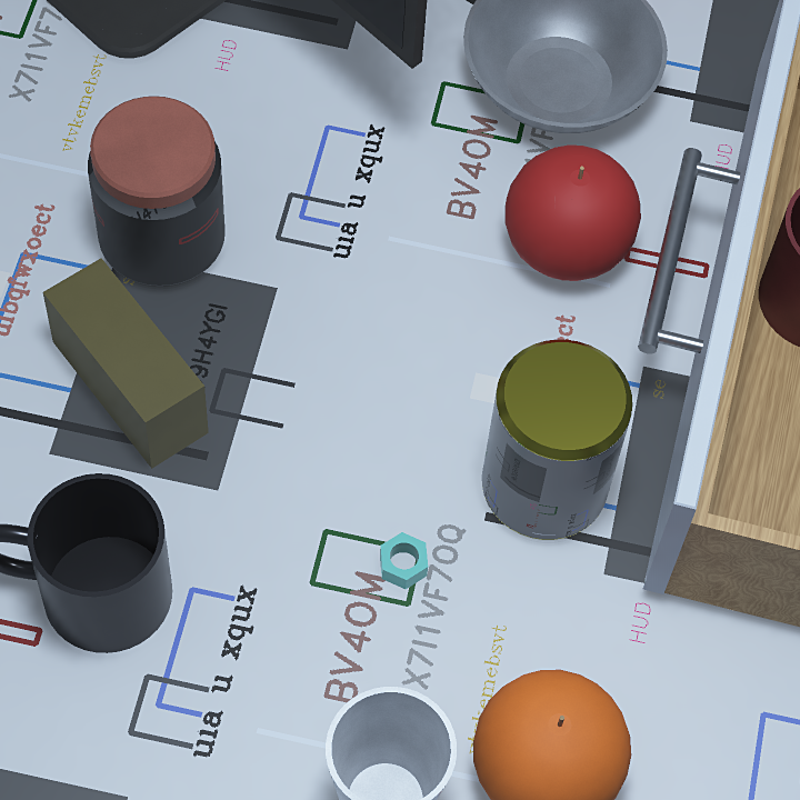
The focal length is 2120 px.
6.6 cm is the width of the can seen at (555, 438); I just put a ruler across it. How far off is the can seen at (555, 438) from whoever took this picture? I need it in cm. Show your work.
Real size = 6.6 cm (given)
Edge pixels: (490, 428), (620, 451)
Apparent size = √((620 - 490)² + (451 - 428)²) = 132 px
Distance = focal length · real size / apparent size = 2120 · 6.6 / 132 = 106.0 cm
